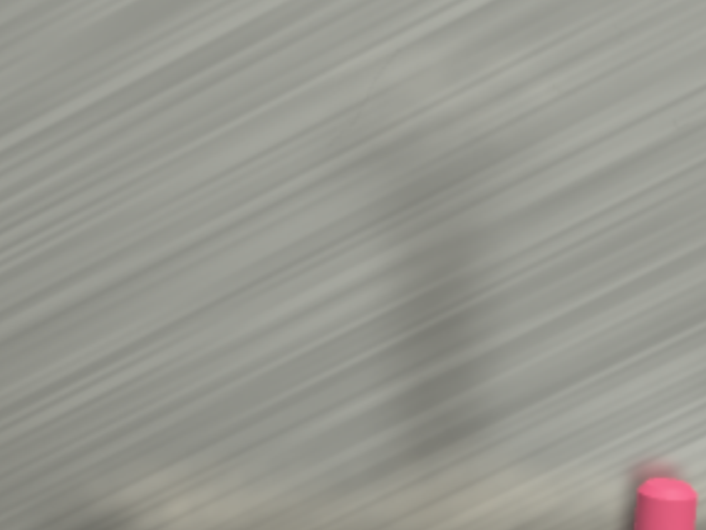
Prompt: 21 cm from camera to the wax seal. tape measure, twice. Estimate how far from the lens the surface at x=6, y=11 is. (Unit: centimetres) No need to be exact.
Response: around 14 cm

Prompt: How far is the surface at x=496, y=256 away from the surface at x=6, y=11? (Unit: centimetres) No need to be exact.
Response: around 6 cm

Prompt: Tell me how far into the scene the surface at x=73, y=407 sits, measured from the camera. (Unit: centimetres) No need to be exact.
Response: around 15 cm

